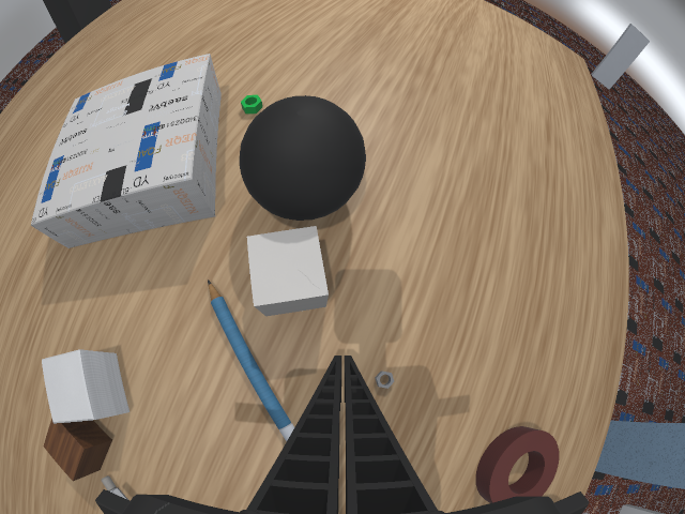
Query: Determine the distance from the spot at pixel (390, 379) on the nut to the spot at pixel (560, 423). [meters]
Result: around 0.151 meters
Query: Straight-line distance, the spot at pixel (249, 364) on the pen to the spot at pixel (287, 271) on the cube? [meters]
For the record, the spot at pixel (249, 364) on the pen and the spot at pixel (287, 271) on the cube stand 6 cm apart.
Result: 0.06 meters
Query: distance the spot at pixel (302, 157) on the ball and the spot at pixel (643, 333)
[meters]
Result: around 1.885 meters
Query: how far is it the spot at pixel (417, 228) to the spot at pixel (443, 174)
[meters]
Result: around 0.056 meters
